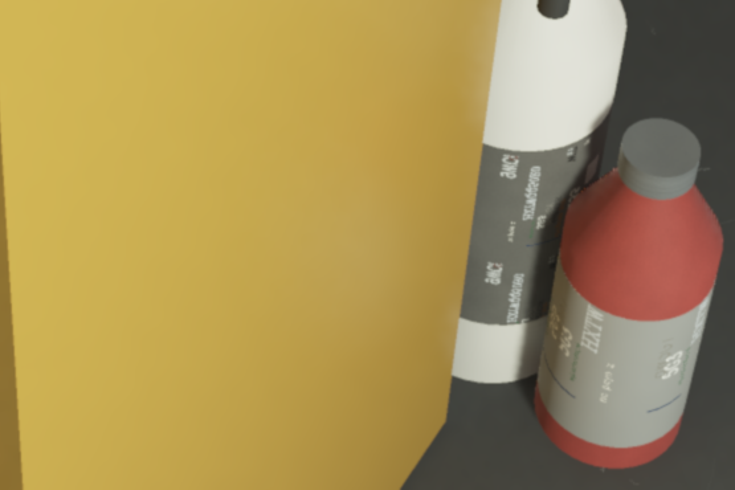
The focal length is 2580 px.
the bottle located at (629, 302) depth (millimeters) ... 999
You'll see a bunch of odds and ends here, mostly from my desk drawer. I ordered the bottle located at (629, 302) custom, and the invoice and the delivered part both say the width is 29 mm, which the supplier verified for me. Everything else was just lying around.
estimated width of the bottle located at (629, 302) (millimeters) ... 29
